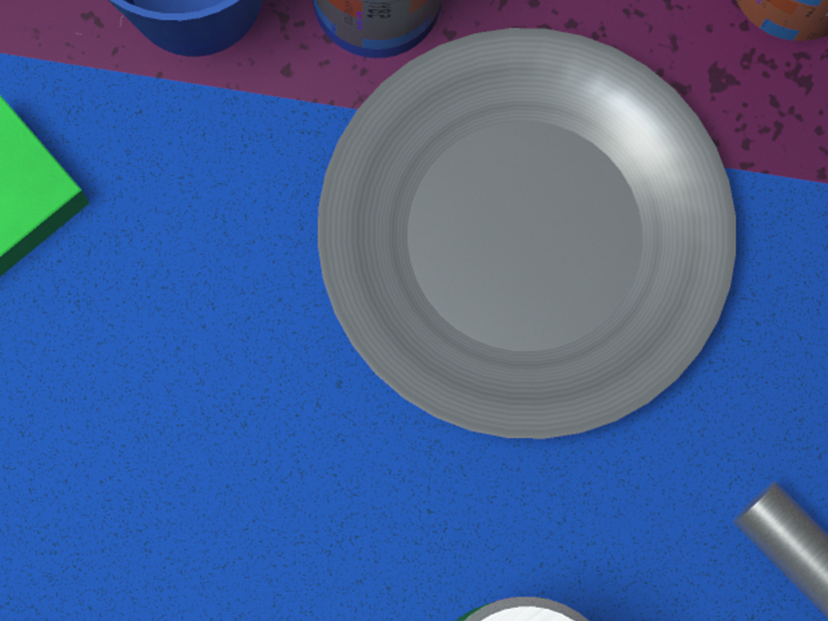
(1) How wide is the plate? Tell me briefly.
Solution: Measured across, the plate comes to 7.5 inches.
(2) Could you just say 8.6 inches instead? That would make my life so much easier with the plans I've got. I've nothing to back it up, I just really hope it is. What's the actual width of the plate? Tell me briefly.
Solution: The width across the plate works out to 7.5 inches.
